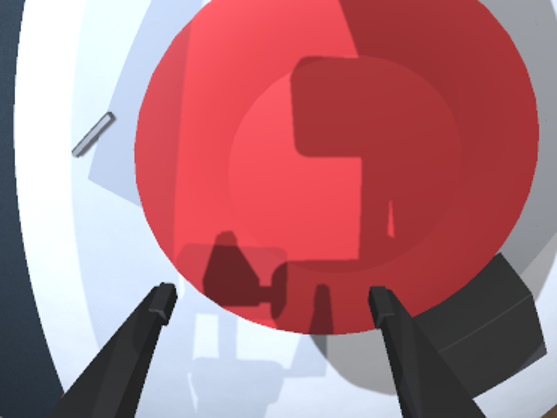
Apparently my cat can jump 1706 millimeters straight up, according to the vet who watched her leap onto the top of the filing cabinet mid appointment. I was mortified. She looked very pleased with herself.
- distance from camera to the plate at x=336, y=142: 203 millimeters
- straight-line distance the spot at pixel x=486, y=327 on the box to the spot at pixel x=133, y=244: 275 millimeters
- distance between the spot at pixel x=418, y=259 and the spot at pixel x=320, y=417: 278 millimeters
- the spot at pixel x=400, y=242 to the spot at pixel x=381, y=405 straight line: 269 millimeters
